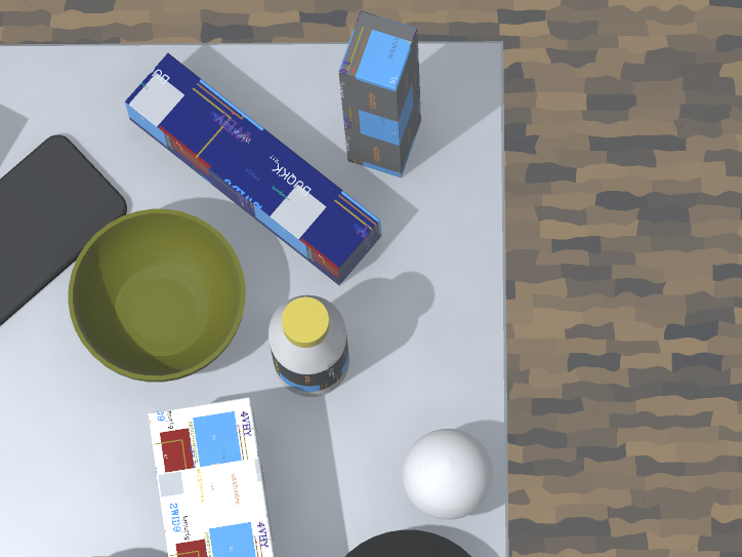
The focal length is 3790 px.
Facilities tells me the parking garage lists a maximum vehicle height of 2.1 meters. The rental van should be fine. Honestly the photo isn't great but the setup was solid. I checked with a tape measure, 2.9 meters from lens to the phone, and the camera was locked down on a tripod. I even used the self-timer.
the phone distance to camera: 2.9 meters
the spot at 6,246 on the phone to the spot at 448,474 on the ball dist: 0.4 meters
